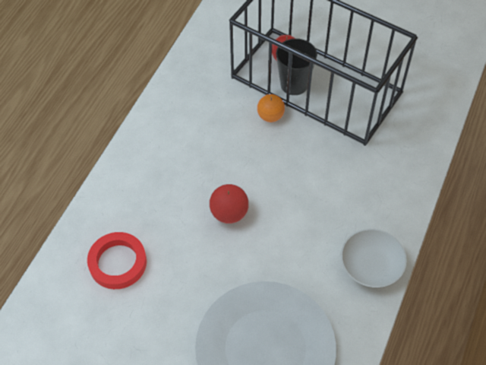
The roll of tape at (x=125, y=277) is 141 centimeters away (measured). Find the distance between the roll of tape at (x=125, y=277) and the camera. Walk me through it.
Distance from the camera = 141.0 cm, as given
So the depth is 141.0 cm.
